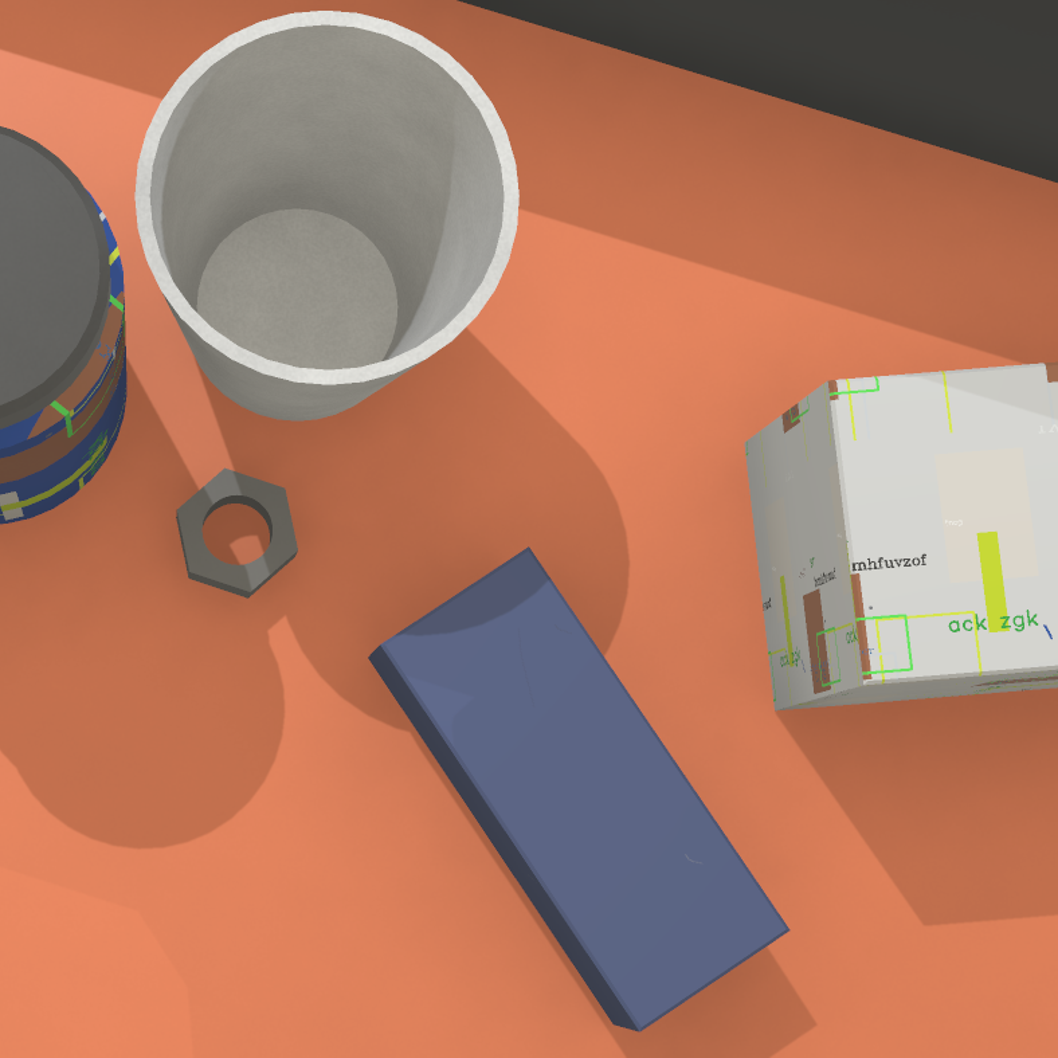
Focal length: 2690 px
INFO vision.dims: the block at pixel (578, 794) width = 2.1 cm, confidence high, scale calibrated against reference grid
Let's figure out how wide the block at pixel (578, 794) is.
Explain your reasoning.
True span ~ 2.1 cm (given)
There's nothing to calculate: the width is 2.1 cm.
